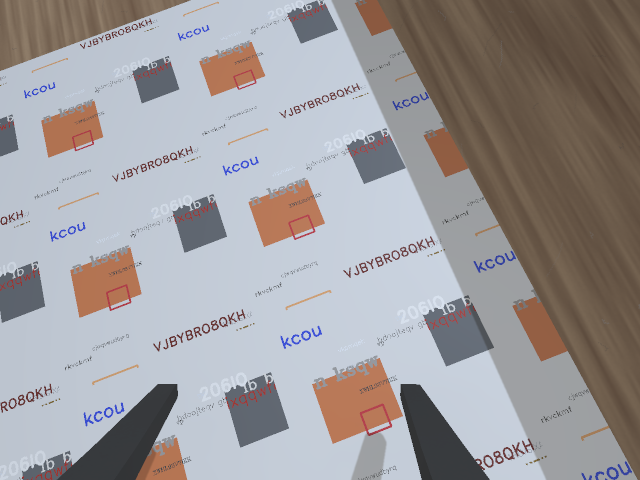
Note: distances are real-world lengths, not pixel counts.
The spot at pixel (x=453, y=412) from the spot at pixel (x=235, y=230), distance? 9.1 cm
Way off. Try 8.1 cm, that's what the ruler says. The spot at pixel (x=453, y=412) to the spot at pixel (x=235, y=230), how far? 8.1 cm
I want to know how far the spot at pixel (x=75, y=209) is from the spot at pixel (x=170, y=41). 7 cm
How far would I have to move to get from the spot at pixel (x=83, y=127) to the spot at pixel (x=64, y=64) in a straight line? 3 cm
